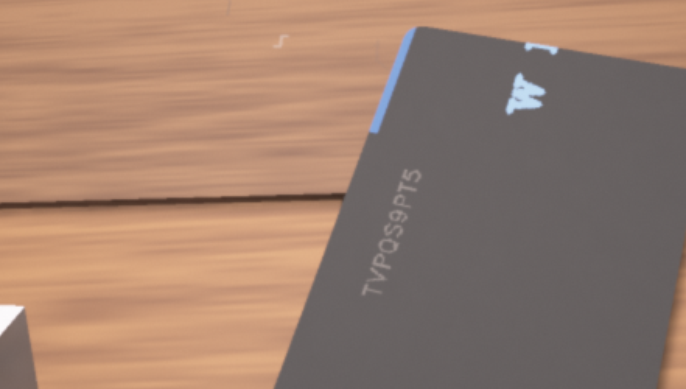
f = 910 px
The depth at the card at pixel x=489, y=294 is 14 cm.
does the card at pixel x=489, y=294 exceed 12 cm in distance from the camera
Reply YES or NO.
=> YES.
